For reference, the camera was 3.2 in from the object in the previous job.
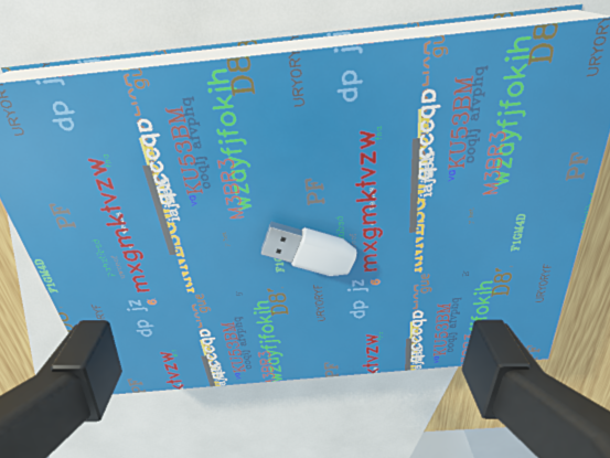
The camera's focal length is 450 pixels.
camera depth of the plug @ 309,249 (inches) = 6.3
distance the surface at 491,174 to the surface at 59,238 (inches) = 6.2
